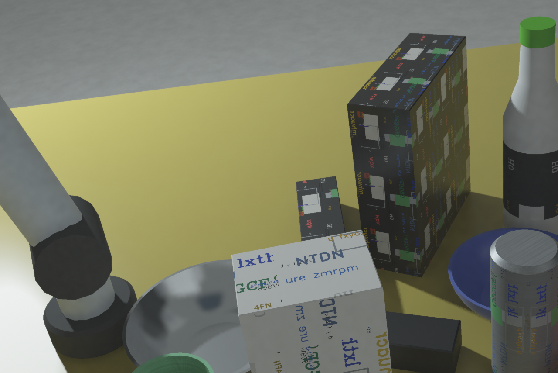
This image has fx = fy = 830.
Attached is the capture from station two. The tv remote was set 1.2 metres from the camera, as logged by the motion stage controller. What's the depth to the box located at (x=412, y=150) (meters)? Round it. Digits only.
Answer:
0.74
